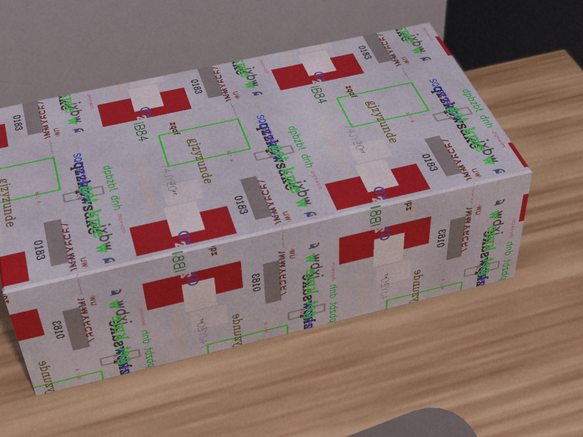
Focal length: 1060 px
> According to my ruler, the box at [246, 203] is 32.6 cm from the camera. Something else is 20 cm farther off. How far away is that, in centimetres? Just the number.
52.6
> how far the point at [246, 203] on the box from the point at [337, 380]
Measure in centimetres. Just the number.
6.5
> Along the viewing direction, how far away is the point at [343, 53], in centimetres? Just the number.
37.9
